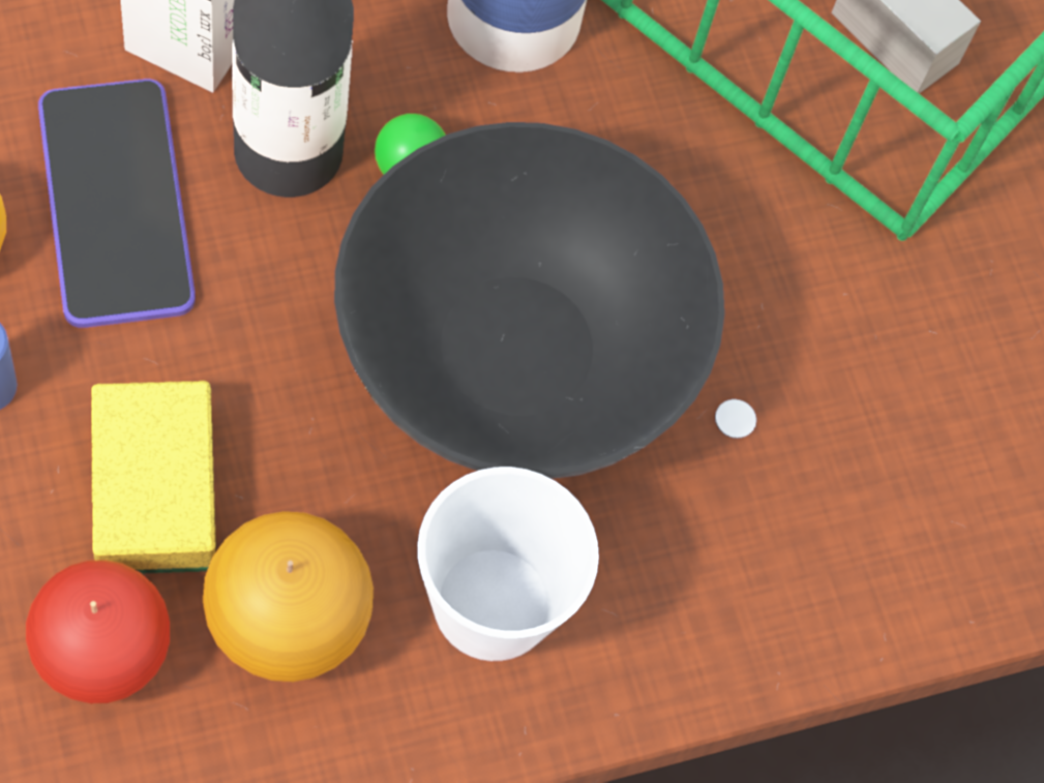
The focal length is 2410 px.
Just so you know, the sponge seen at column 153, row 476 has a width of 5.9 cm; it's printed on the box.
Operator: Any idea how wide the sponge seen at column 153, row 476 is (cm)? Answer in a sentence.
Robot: The stated value is 5.9 cm.
